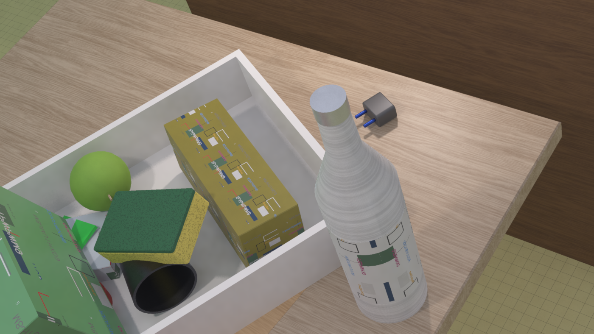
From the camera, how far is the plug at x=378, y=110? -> 43.4in
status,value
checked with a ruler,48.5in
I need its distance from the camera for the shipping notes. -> 48.5in
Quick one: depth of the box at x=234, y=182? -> 44.2in
